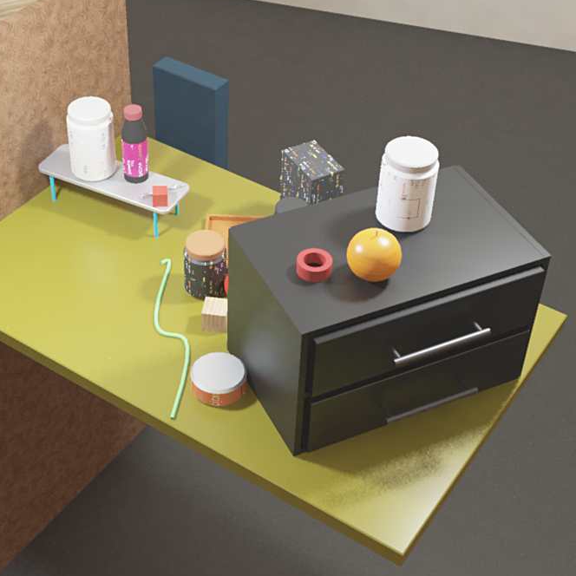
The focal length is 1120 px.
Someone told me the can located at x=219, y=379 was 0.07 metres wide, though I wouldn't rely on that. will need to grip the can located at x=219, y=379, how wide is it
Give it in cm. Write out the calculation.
Distance: about 168.0 cm
Opposite edges: (191, 379), (246, 379)
Apparent span = 246 - 191 = 55 px
Real span = distance * apparent span / focal length = 168.0 * 55 / 1120 = 8.2 cm
